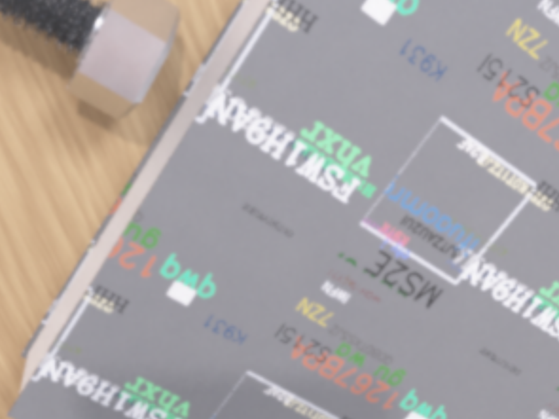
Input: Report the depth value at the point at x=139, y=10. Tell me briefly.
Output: 162 mm or so.
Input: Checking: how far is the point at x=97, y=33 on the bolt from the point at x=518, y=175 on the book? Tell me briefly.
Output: Straight line: 100 mm.
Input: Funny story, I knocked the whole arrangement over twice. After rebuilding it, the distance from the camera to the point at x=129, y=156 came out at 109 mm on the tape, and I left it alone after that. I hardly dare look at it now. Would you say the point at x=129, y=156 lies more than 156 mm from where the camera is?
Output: no
